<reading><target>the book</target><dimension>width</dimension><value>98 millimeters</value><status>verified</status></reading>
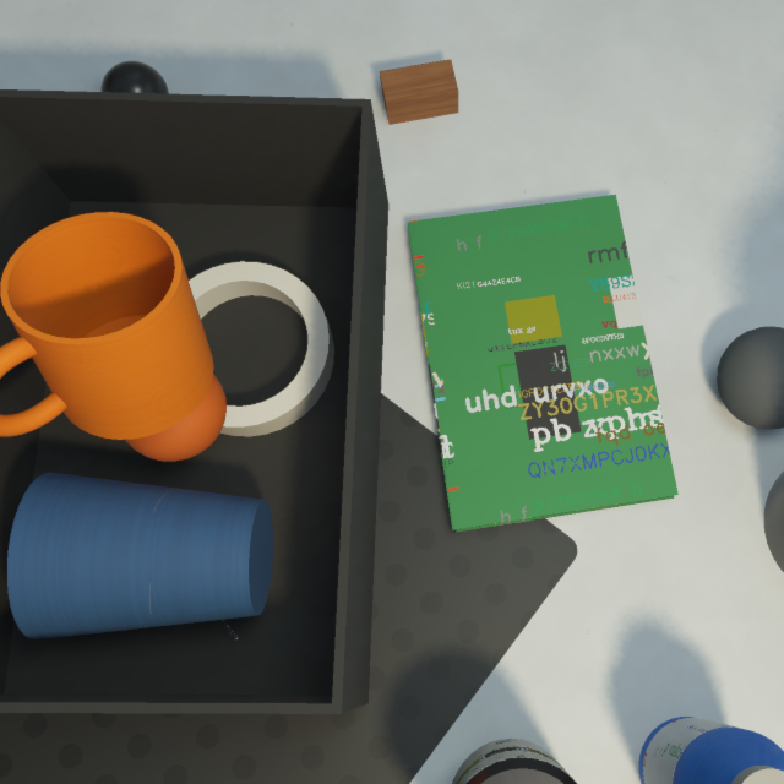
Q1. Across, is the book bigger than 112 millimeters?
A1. nope

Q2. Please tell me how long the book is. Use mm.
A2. ~145 millimeters

